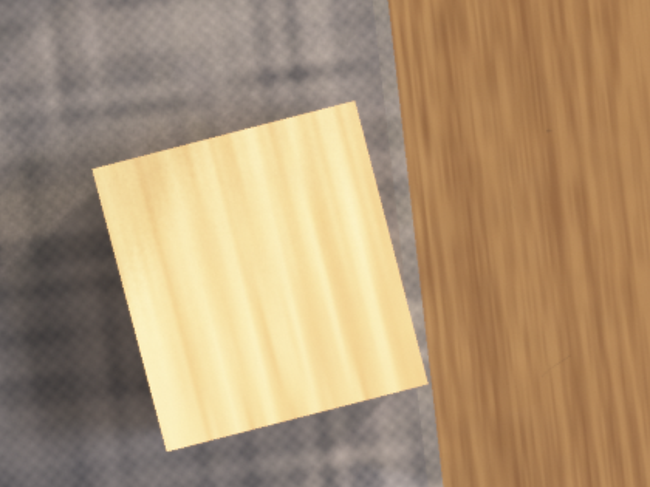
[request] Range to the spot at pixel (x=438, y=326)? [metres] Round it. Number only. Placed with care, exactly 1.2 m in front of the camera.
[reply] 1.2
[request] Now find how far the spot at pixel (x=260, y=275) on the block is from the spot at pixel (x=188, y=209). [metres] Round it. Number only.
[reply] 0.01
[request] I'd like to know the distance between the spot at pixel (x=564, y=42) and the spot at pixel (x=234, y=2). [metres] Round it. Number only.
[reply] 0.91
